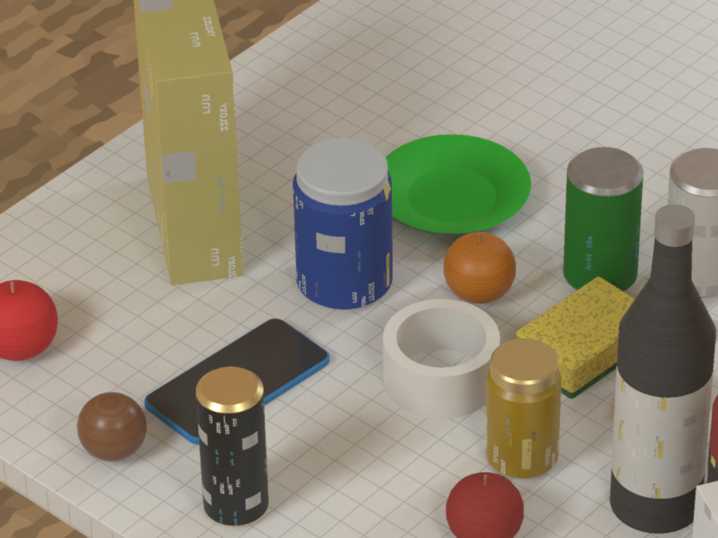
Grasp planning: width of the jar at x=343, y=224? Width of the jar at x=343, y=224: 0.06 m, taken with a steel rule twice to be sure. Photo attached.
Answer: 0.06 m
